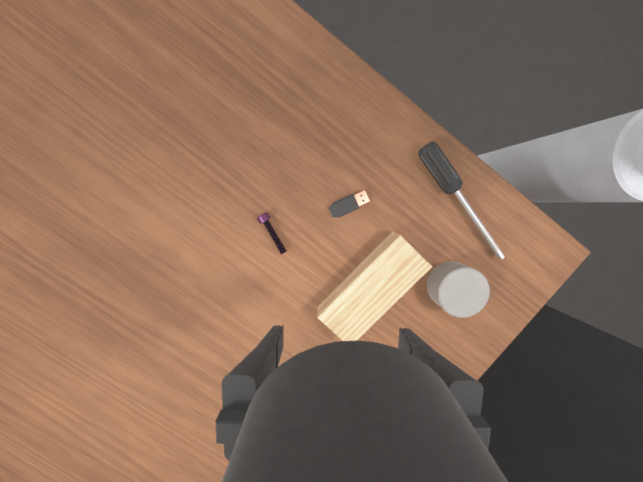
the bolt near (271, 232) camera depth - 29 centimeters
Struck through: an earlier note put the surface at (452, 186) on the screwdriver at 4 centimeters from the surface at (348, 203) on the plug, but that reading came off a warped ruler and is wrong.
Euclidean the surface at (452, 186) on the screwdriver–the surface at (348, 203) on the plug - 10 centimeters
